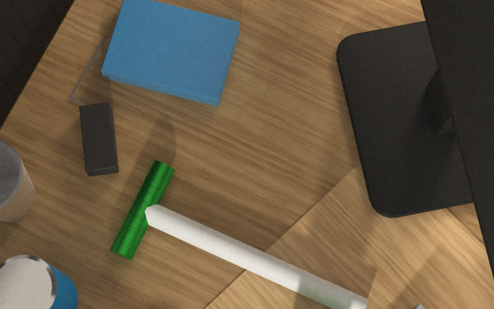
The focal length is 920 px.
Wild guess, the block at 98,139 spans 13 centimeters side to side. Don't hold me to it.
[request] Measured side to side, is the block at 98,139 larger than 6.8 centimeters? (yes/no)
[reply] no
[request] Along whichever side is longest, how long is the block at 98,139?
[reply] 8 centimeters
